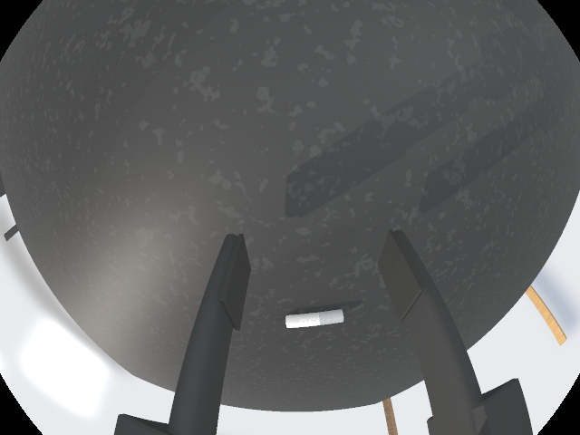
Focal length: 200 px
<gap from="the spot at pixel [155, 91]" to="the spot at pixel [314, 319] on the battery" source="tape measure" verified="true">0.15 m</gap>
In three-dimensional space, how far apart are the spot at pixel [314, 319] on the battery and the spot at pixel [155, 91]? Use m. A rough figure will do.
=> Using the given value, 0.15 m.
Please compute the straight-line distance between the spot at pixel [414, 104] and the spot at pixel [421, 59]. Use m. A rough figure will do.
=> 0.02 m
